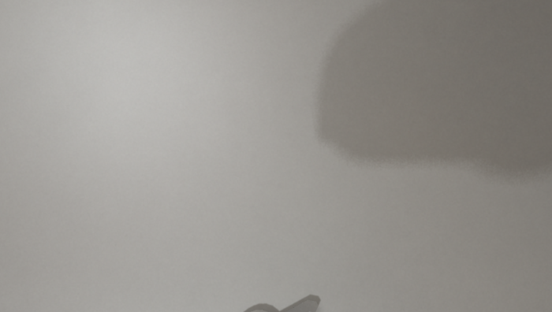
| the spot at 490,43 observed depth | 25.6cm. |
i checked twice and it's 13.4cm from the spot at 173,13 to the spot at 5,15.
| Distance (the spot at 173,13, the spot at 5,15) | 13.4cm. |
